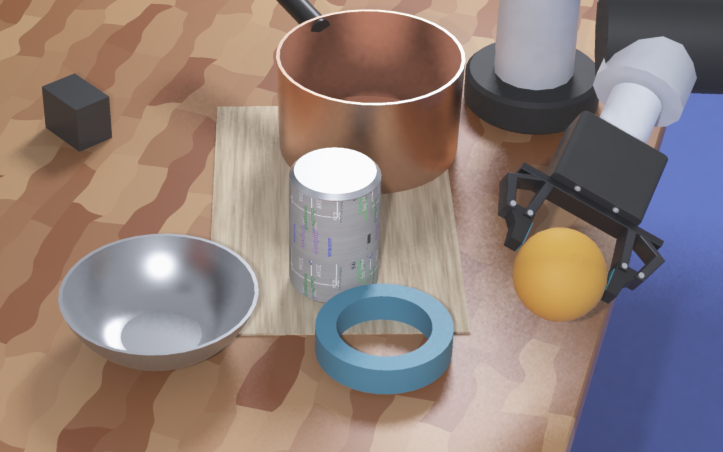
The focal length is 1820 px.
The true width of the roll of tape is 0.1m.
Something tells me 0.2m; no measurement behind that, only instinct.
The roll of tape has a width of 0.1m.
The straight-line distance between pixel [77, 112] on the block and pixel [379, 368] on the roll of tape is 0.4m.
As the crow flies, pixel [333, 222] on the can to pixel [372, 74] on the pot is 0.3m.
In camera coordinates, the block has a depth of 1.6m.
